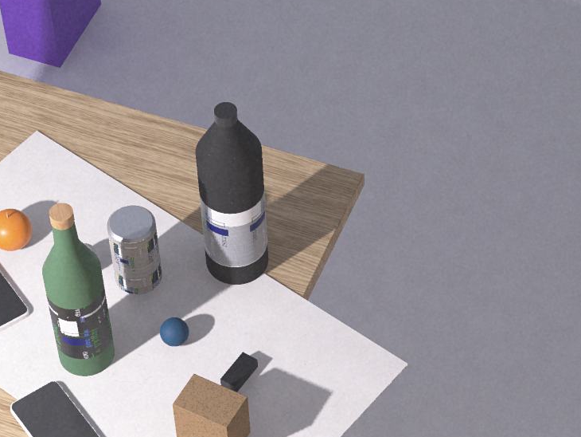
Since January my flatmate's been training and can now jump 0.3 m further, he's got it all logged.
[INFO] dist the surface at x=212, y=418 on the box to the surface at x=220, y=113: 0.4 m
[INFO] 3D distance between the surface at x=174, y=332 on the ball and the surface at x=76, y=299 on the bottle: 0.2 m
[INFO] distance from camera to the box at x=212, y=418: 2.6 m
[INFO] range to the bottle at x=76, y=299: 2.6 m
